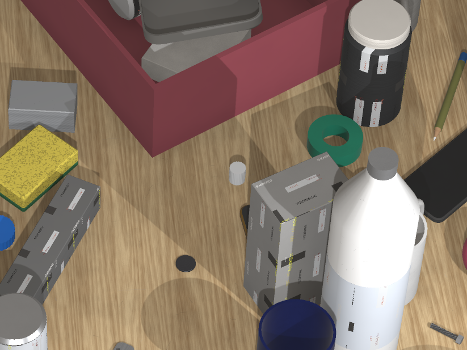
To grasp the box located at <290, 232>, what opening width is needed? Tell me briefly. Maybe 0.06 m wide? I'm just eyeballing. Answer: About 0.09 m across.
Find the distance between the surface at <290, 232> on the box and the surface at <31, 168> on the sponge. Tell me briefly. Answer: Somewhere around 0.36 m.
